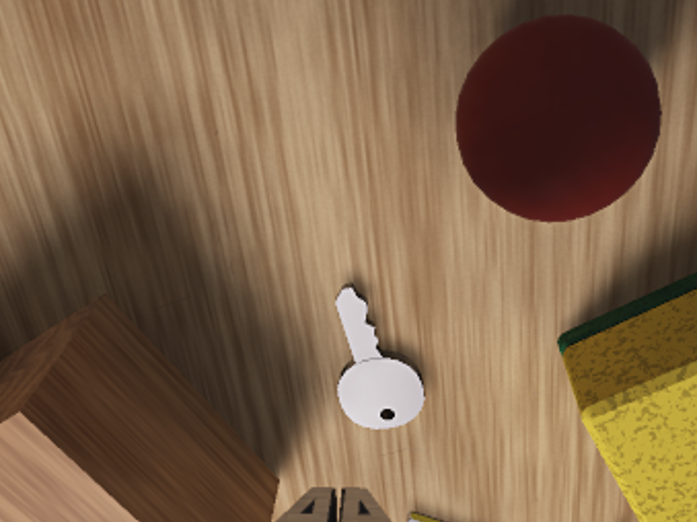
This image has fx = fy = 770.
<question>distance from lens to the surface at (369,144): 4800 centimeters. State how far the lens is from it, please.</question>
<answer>About 18 centimeters, going by the photo. Is 4800 centimeters a typo?</answer>
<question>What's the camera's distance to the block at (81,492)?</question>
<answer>Its depth is about 16.5 centimeters.</answer>
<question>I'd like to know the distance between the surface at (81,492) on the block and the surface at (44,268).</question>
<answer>They're about 6.2 centimeters apart.</answer>
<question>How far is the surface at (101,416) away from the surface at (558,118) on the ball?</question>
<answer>Approximately 11.7 centimeters.</answer>
